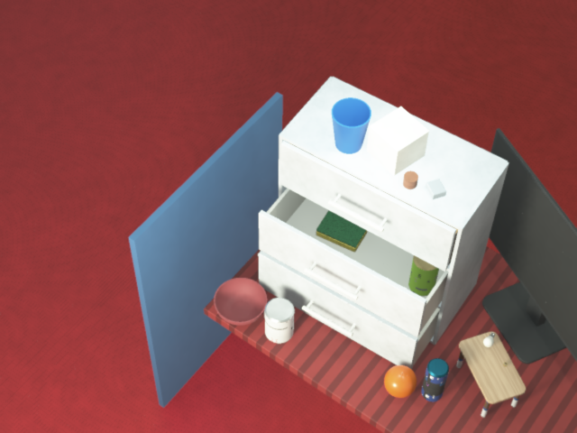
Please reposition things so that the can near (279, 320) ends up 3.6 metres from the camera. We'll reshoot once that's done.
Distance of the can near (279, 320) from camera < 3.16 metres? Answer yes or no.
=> Yes
